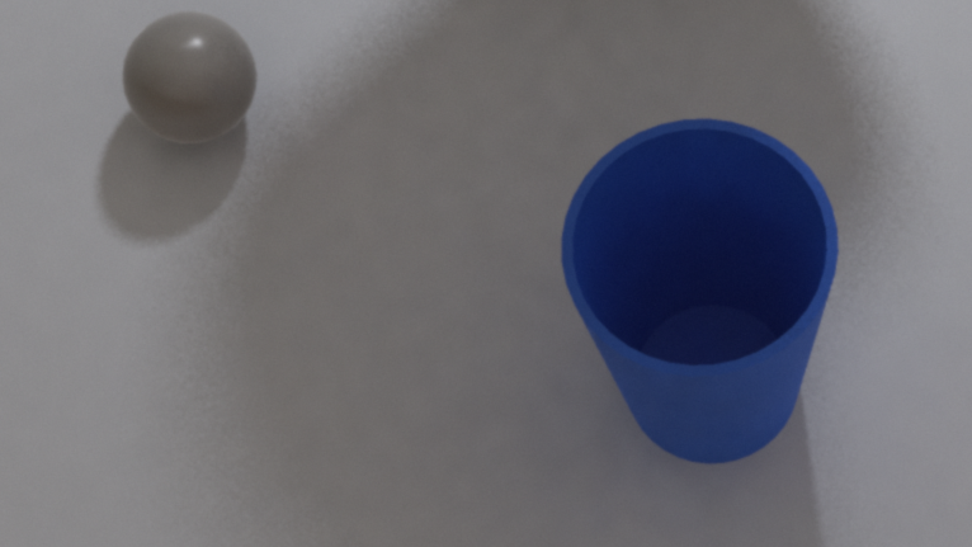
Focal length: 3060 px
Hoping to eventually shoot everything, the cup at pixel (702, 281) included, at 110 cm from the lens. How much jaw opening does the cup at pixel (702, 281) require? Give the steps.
Depth ≈ 80.1 cm
Edges: (562, 245), (819, 324)
Size in pixels = √((819 − 562)² + (324 − 245)²) = 269 px
True size = depth × size in pixels ÷ focal length = 80.1 × 269 ÷ 3060 = 7.0 cm
